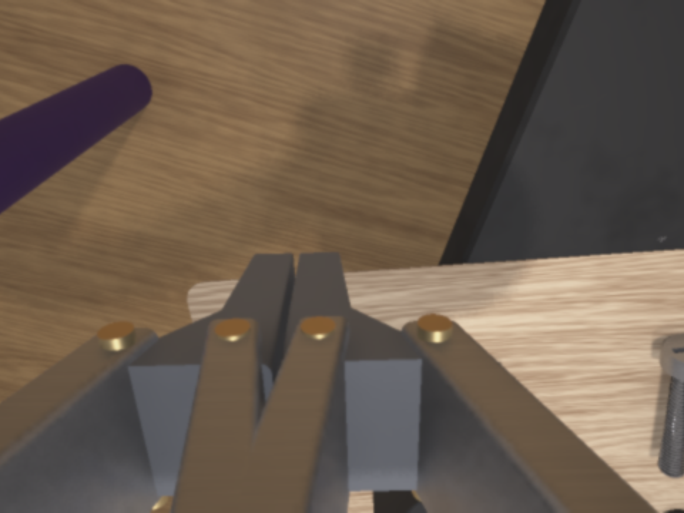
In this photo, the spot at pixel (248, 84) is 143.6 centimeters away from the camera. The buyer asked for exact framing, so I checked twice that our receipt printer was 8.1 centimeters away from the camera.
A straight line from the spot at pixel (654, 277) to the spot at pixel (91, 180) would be 155.8 centimeters long.
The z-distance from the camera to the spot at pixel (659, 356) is 31.3 centimeters.
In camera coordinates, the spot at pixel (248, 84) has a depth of 143.6 centimeters.
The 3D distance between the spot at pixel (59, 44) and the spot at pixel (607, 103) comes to 148.6 centimeters.
